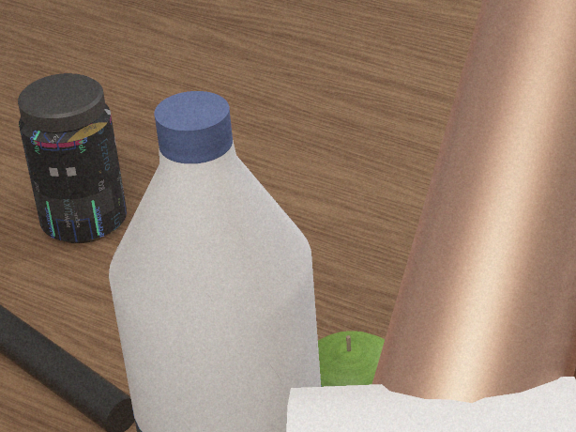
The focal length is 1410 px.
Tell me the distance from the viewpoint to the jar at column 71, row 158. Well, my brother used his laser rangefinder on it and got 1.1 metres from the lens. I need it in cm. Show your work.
Depth ≈ 110.0 cm (from the question)
No estimate is needed, so the answer is 110.0 cm.
